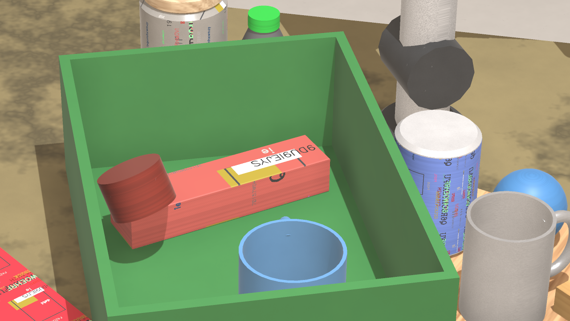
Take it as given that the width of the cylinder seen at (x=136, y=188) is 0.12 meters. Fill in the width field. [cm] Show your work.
Real size = 12.0 cm (given)
No estimate is needed, so the answer is 12.0 cm.
